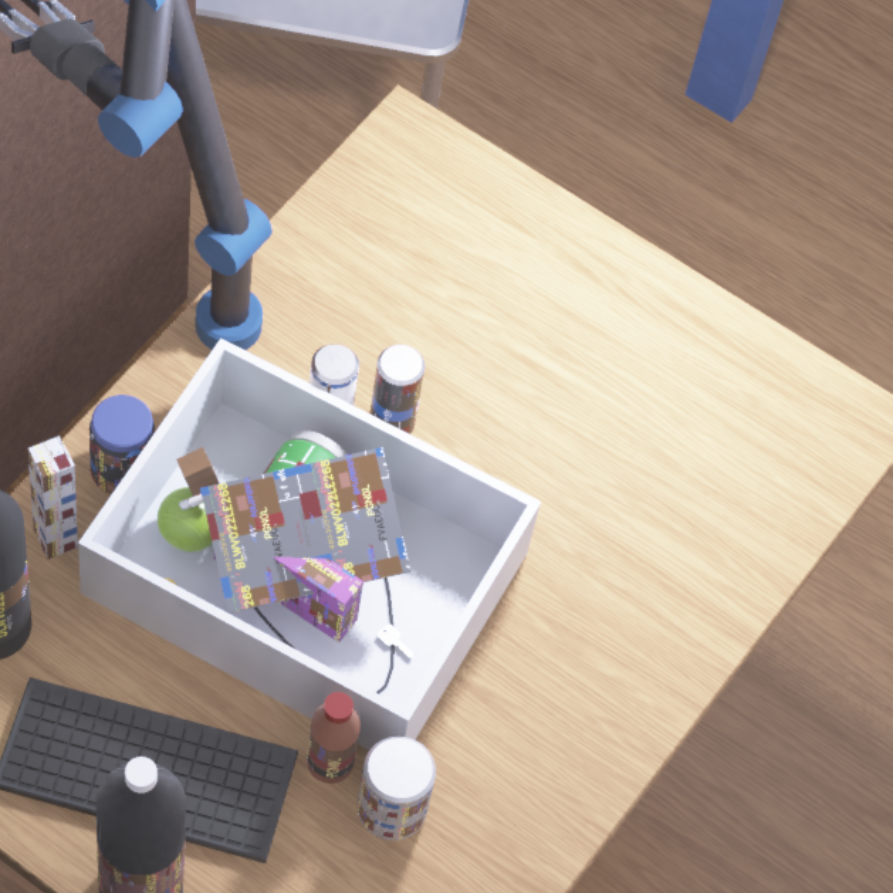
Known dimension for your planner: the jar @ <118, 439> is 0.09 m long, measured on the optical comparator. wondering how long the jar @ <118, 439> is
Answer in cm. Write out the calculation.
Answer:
Actual span = 9.0 cm (given)
There's nothing to calculate: the length is 9.0 cm.
